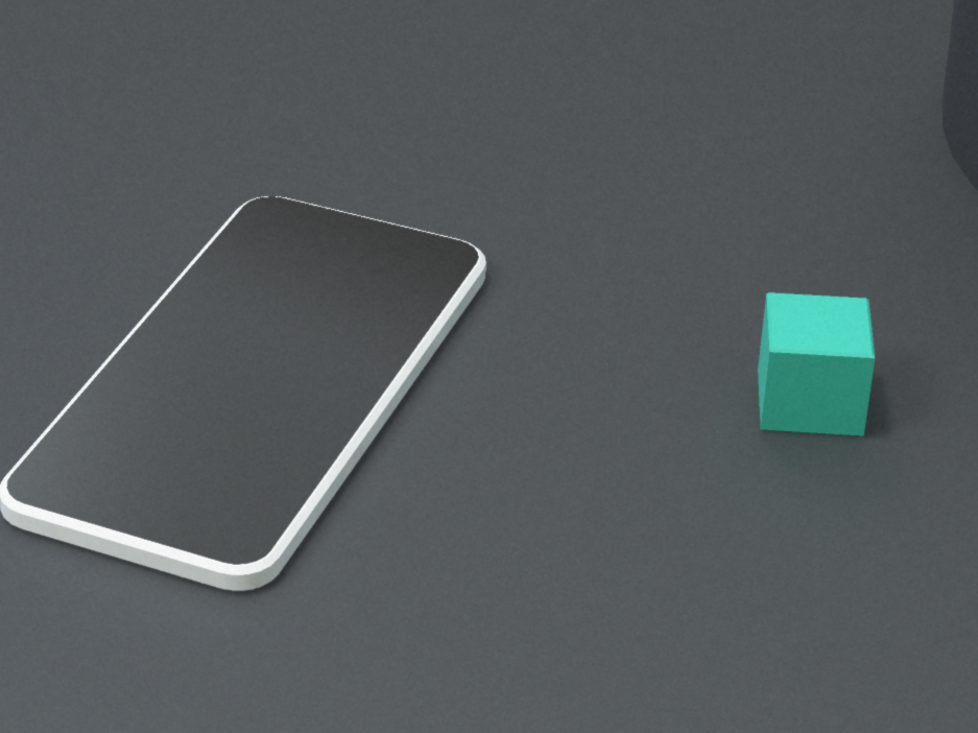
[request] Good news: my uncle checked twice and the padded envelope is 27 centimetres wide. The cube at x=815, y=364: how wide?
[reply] Approximately 2.9 centimetres.
